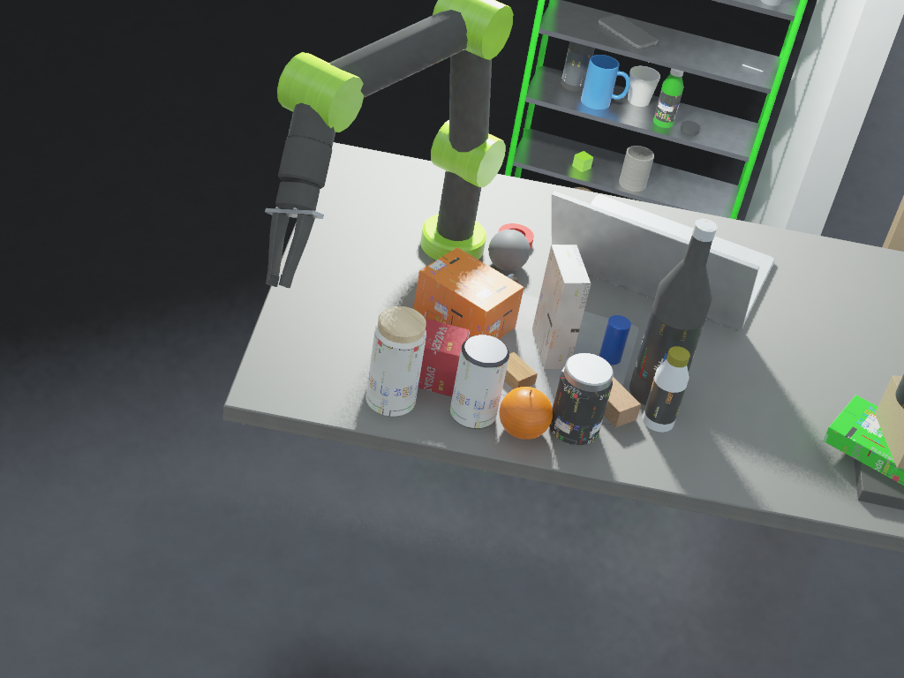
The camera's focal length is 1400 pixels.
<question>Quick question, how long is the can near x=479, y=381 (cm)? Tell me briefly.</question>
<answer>Looks like 13 centimeters.</answer>
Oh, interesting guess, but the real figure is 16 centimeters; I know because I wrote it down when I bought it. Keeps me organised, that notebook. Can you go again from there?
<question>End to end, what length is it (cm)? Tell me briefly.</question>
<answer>16 centimeters.</answer>
